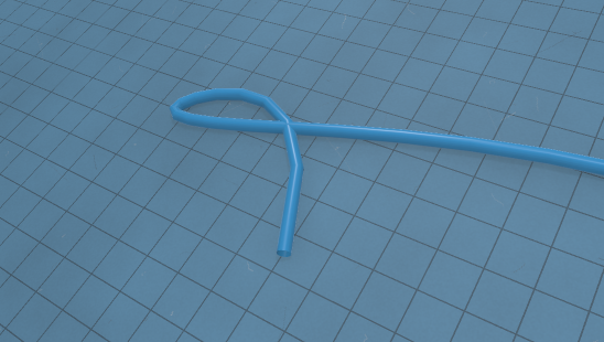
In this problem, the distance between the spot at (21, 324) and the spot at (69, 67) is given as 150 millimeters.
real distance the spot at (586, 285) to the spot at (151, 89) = 214 millimeters
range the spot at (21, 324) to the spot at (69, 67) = 150 millimeters
